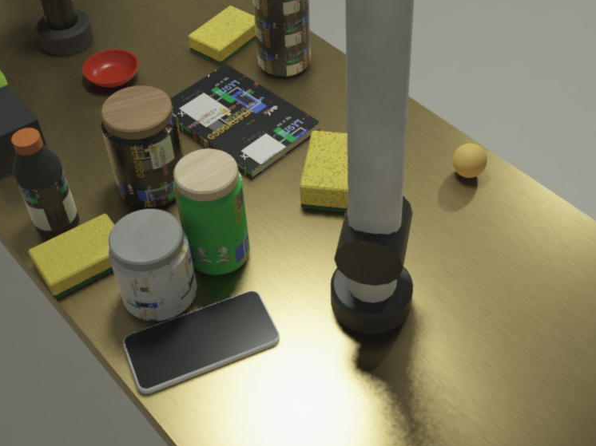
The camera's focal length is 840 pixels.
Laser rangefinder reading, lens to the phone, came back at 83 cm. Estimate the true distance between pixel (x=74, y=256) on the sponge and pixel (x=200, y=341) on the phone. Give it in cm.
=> 17.1 centimetres.
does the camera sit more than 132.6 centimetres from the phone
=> Nope.
